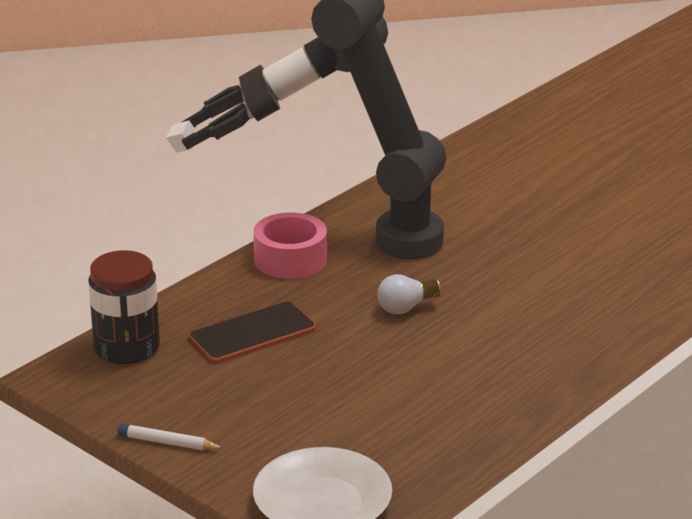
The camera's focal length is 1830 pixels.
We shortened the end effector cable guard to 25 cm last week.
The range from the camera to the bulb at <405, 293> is 246 cm.
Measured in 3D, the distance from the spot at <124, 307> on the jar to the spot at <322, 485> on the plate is 37 cm.
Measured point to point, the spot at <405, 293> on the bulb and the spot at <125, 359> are 38 cm apart.
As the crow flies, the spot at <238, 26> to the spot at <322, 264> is 236 cm.
